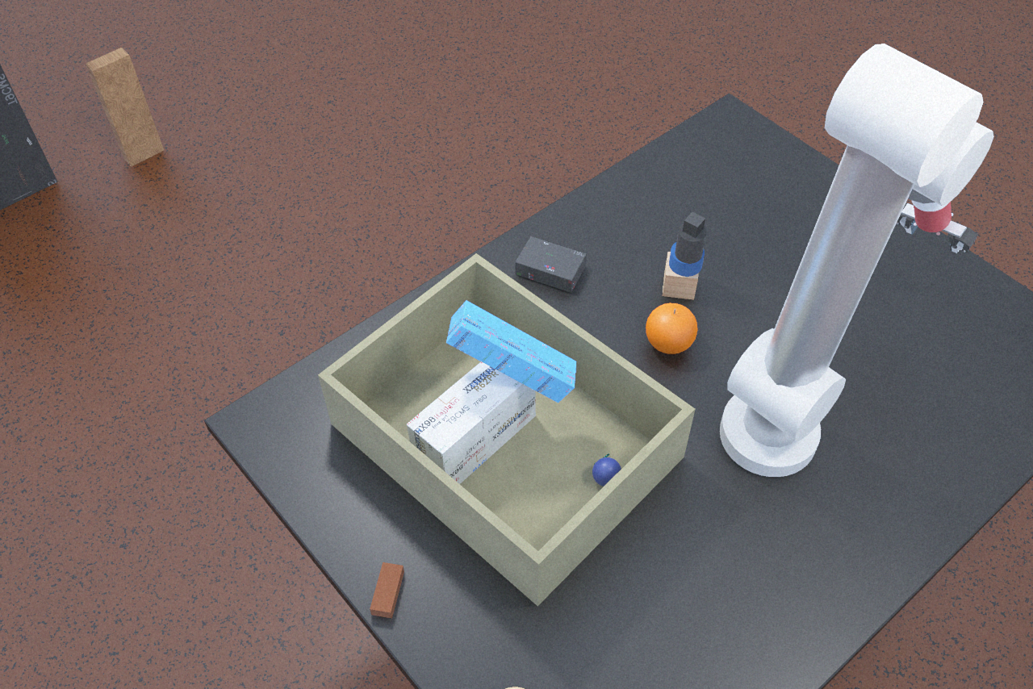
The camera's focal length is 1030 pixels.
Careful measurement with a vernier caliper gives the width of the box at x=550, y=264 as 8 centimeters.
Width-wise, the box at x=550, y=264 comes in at 8 centimeters.
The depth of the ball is 161 centimeters.
